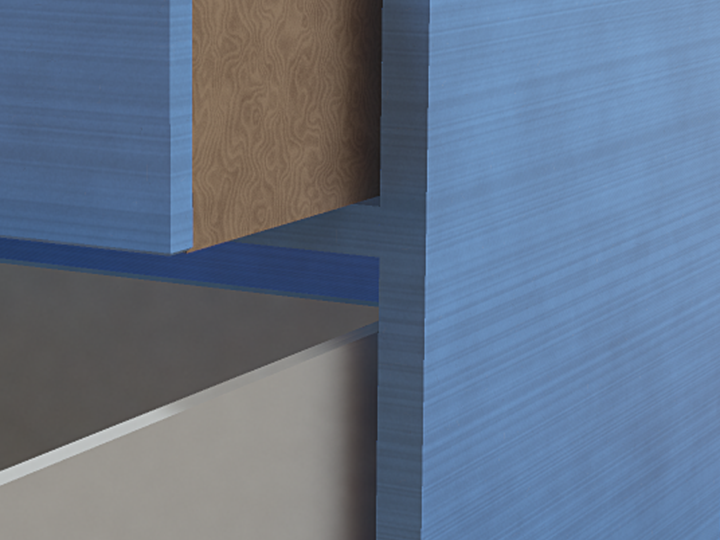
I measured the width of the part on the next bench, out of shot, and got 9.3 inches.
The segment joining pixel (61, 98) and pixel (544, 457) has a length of 10.9 inches.
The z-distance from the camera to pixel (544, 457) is 34.7 inches.
